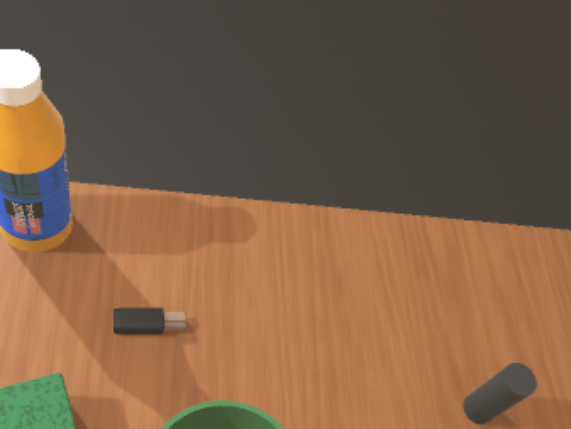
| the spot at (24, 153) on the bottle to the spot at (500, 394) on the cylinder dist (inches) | 13.3 |
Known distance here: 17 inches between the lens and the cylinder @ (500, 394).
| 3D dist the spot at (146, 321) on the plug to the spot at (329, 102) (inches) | 58 |
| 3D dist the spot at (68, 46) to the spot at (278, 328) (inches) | 58.4 |
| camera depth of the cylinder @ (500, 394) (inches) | 17 |
